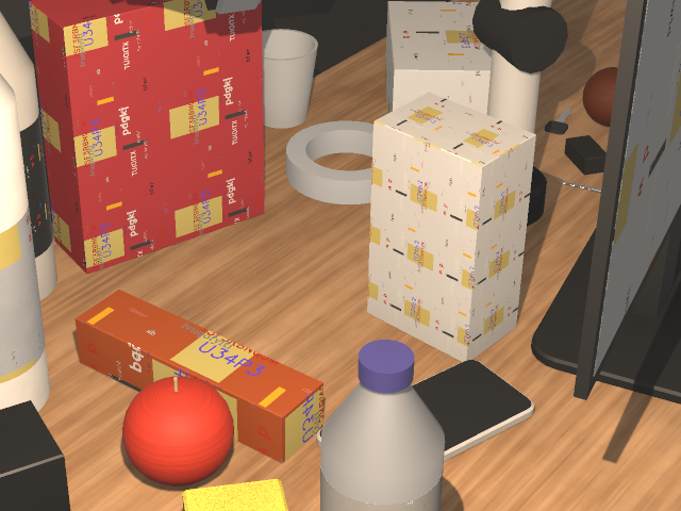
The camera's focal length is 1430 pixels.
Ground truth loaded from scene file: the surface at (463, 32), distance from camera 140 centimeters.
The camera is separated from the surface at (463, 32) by 140 centimeters.
